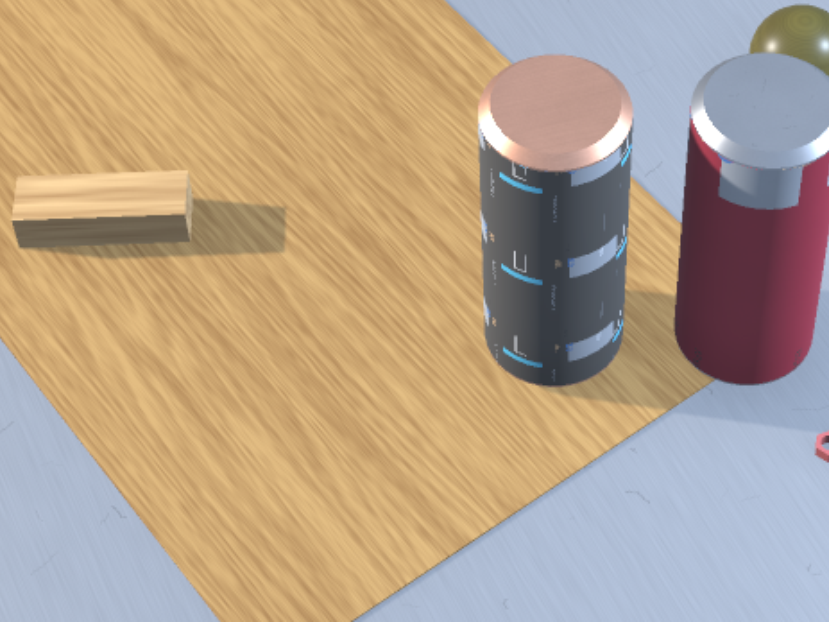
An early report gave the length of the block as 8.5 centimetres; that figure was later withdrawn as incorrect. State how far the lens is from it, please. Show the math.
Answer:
Actual size ≈ 7.0 cm
Edges: (13, 212), (192, 205)
Apparent size = sqrt((192 - 13)^2 + (212 - 205)^2) = 179 px
Focal length ≈ 2290 px
Distance = focal length * actual size / apparent size = 2290 * 7.0 / 179 = 89.6 cm
